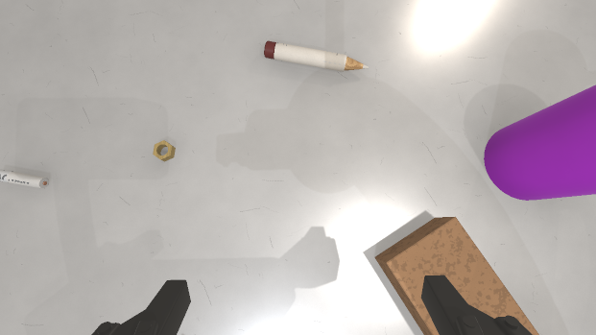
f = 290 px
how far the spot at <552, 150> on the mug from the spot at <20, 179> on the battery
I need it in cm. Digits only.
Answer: 42.3
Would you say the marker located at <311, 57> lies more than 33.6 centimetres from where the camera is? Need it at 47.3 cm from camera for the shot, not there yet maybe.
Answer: No
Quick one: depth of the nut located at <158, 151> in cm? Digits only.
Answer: 27
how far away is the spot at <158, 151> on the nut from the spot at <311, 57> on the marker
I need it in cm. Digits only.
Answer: 16.7
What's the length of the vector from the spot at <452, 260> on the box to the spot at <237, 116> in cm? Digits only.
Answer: 21.8
